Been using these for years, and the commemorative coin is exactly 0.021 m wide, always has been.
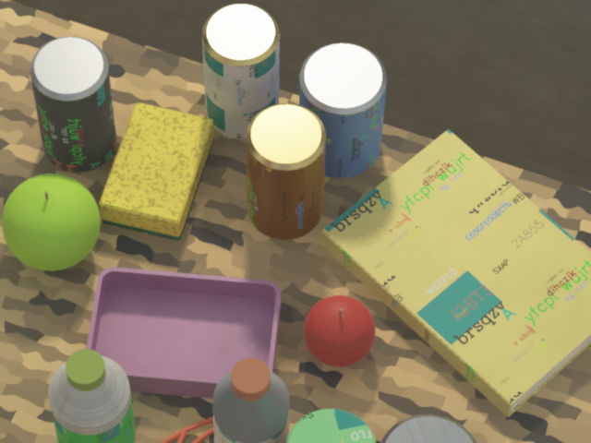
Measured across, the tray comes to 0.1 m.
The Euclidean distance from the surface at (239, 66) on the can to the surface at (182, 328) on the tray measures 0.2 m.
